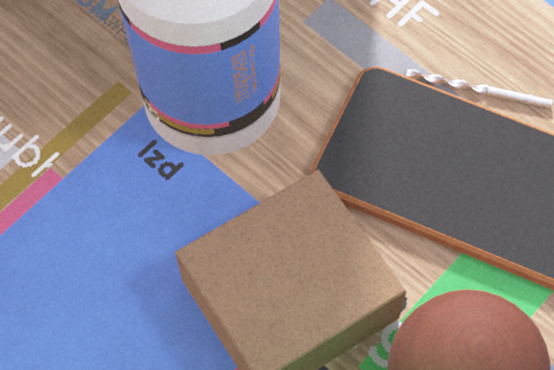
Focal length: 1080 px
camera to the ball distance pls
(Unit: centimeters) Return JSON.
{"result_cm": 38.7}
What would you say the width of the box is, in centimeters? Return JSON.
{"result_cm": 7.2}
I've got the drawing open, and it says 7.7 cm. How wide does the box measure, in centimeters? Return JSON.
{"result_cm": 7.7}
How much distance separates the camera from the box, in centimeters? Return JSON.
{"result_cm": 45.4}
